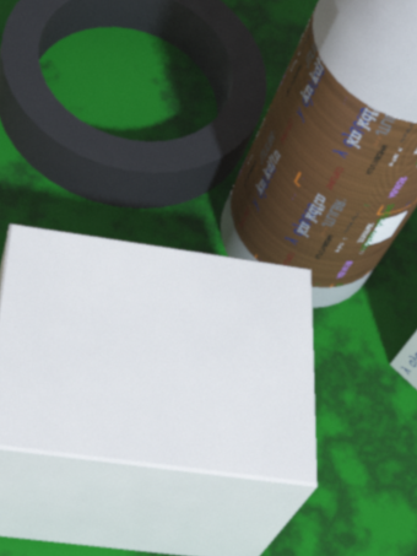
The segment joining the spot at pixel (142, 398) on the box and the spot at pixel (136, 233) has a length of 12 centimeters.
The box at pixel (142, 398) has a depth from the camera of 35.8 centimeters.
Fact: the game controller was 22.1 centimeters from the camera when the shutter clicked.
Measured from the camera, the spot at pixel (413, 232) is 49.9 centimeters away.
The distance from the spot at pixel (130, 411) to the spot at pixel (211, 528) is 5.5 centimeters.
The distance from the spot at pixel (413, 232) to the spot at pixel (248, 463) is 17.4 centimeters.
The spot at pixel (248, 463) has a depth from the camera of 35.6 centimeters.
